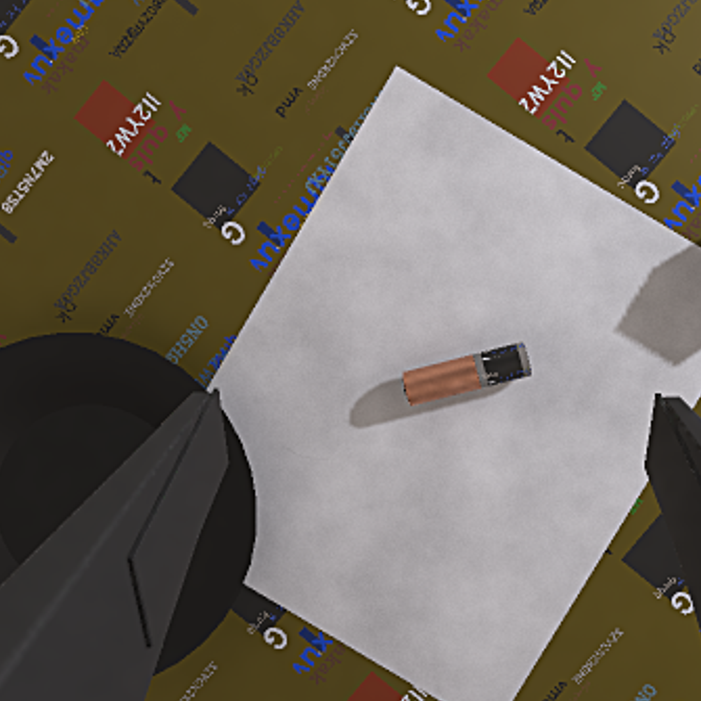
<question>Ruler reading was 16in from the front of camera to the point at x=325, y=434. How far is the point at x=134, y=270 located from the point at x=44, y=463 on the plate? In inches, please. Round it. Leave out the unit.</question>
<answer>4</answer>
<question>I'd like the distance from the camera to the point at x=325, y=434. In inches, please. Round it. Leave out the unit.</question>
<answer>16</answer>
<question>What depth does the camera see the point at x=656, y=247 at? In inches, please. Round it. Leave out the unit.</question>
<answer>15</answer>
